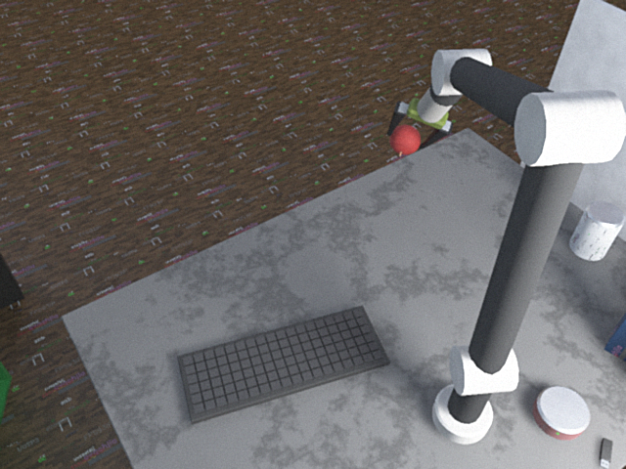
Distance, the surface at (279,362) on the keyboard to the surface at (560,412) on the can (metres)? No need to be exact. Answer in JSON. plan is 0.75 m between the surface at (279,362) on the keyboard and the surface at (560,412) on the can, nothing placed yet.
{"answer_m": 0.48}
